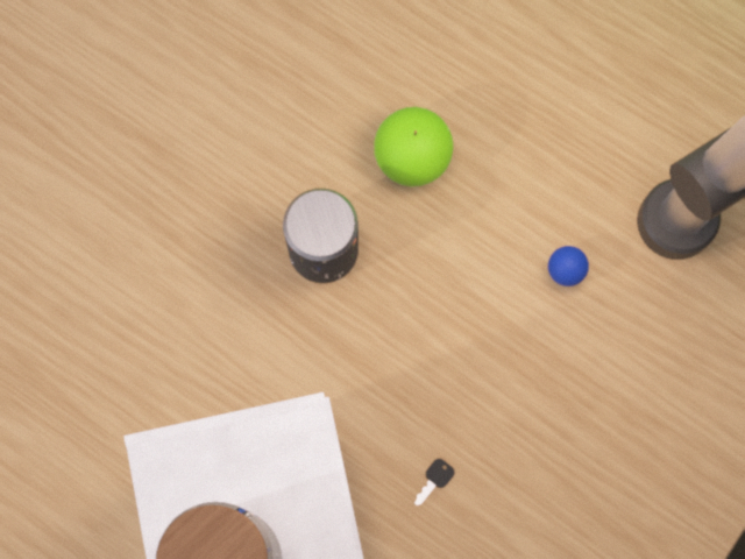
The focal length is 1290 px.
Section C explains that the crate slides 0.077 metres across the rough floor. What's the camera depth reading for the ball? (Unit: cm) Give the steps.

Physical span ~ 4.1 cm
Opposite edges: (547, 266), (588, 266)
Span in the image = 588 - 547 = 41 px
Distance from the camera = focal length * physical span / span in the image = 1290 * 4.1 / 41 = 129.0 cm
